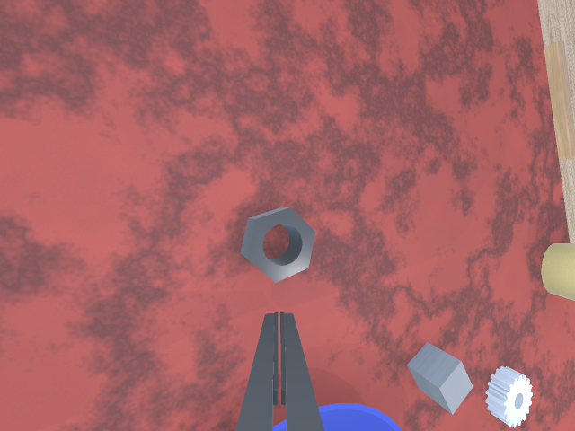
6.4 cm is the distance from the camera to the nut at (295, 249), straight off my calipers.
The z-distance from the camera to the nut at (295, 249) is 6.4 cm.
